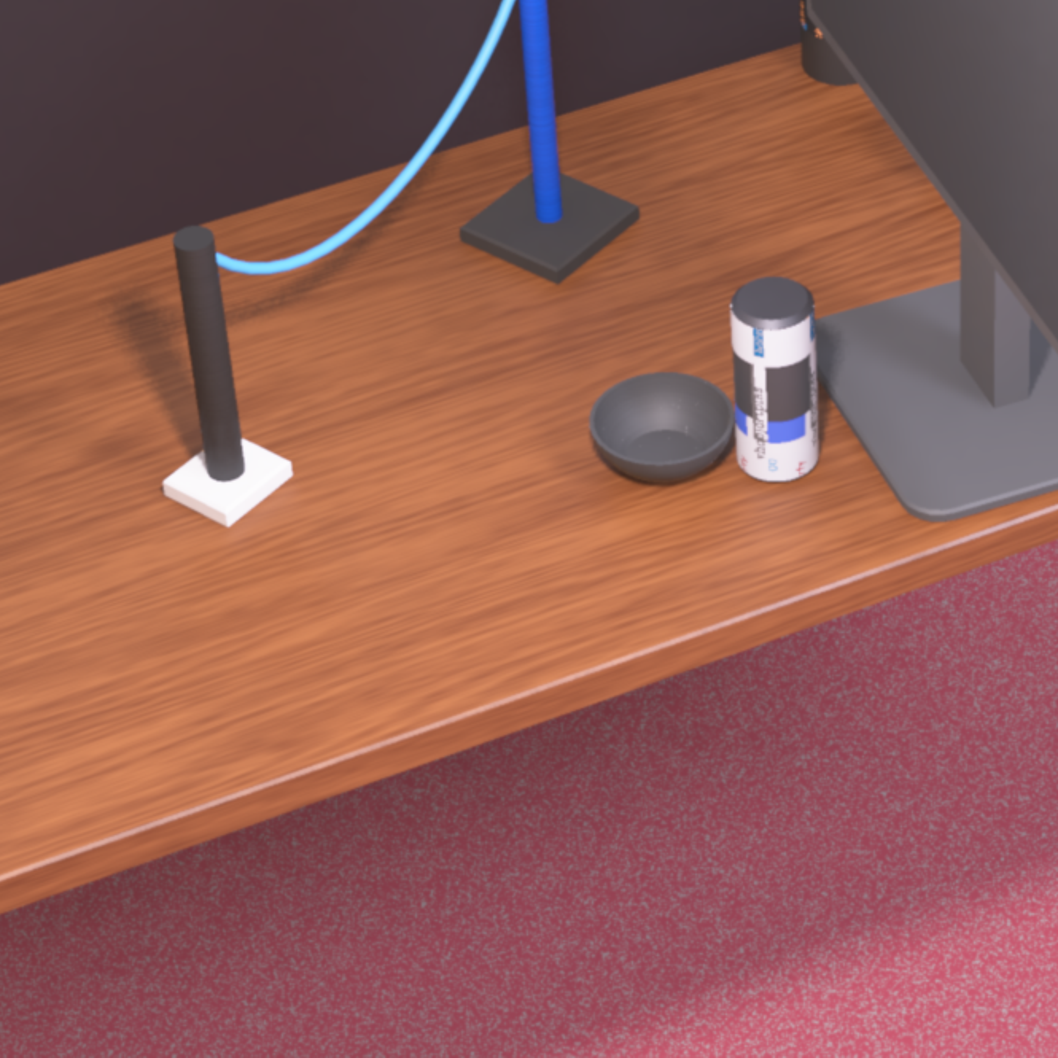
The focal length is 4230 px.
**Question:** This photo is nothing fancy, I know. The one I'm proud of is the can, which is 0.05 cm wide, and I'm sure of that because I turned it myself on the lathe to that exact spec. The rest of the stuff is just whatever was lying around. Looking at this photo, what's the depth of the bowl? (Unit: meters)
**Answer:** 2.78 metres

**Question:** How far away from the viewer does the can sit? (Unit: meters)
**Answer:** 2.68 metres

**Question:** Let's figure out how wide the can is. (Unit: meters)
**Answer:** About 0.05 metres, going by the photo. Is 0.05 cm a typo?

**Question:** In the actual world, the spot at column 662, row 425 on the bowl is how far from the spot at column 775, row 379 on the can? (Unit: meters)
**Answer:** 0.13 metres

